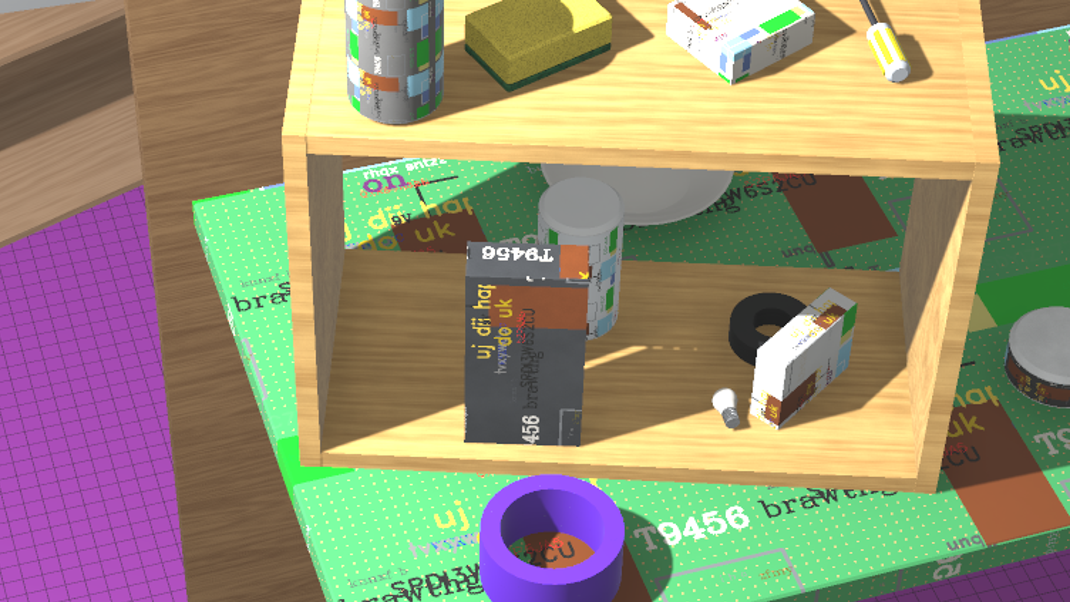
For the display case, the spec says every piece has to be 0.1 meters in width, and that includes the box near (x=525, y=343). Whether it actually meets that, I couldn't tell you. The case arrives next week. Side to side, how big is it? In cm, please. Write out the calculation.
Depth ≈ 199.2 cm
Opposite edges: (466, 342), (584, 346)
Size in pixels = sqrt((584 - 466)^2 + (346 - 342)^2) = 118 px
Focal length ≈ 2720 px
Physical size = depth * size in pixels / focal length = 199.2 * 118 / 2720 = 8.6 cm
